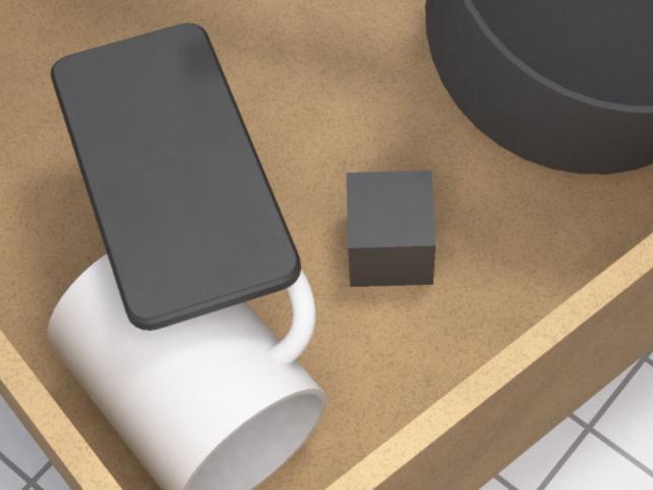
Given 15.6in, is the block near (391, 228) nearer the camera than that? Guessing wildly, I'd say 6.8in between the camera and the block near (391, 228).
no

